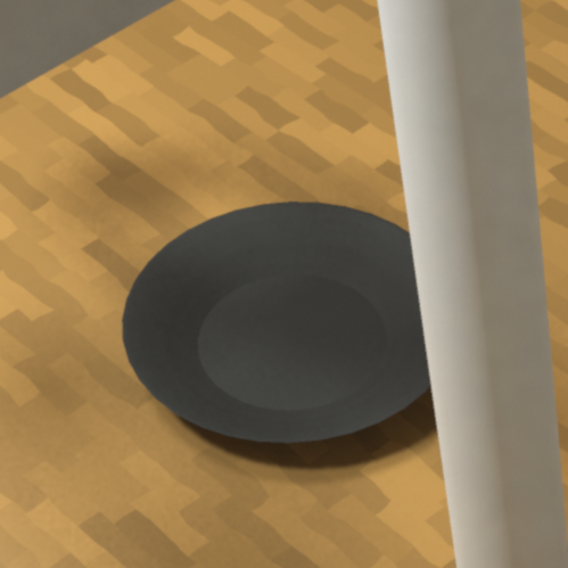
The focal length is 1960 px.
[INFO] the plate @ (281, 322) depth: 102.5 centimetres
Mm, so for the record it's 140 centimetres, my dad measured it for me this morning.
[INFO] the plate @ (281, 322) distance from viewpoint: 140 centimetres
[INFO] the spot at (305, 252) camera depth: 144 centimetres
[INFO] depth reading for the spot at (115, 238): 148 centimetres
